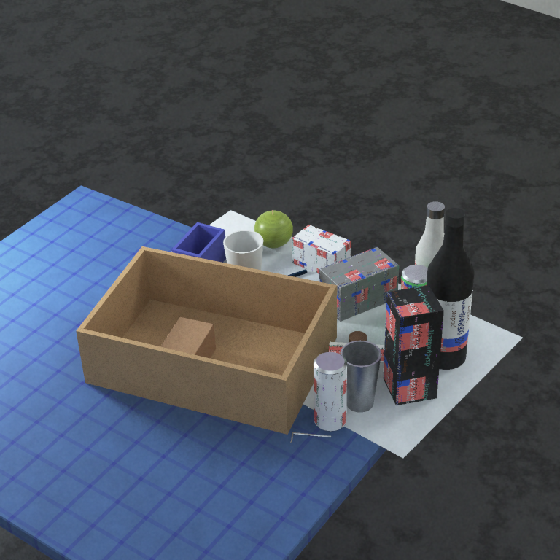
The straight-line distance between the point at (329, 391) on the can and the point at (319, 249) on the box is 0.4 meters.
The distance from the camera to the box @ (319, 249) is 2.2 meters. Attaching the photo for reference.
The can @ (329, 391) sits 1.8 meters from the camera.
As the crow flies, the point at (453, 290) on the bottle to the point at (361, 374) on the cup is 0.2 meters.
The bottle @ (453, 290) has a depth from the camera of 1.9 meters.
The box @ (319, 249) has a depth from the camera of 2.2 meters.
